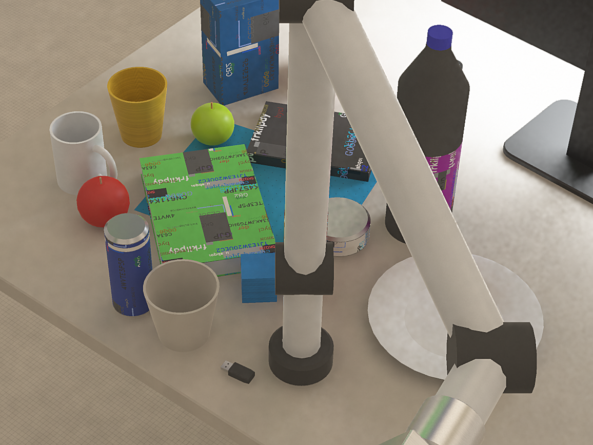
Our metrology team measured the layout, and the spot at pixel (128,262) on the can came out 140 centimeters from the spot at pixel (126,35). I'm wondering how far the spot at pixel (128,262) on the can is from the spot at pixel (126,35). 140 centimeters
